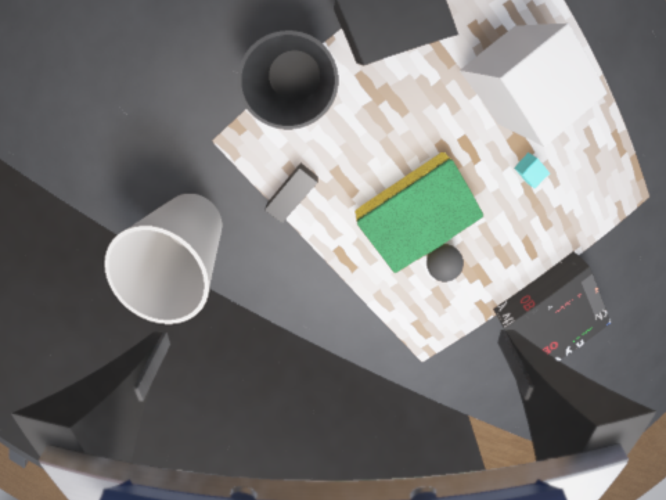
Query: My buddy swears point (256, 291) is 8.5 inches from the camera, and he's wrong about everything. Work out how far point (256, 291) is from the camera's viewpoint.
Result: 17.7 inches
